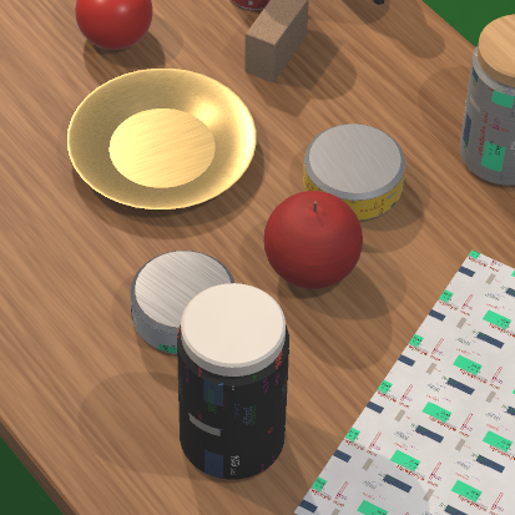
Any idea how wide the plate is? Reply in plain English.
For the plate, the width is 0.16 metres.

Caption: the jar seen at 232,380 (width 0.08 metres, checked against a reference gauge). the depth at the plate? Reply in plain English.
The plate has a depth from the camera of 1.74 metres.

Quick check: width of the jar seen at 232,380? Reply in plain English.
The jar seen at 232,380 measures 0.08 metres across.

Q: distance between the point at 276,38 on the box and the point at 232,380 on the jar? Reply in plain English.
The segment joining the point at 276,38 on the box and the point at 232,380 on the jar has a length of 0.44 metres.

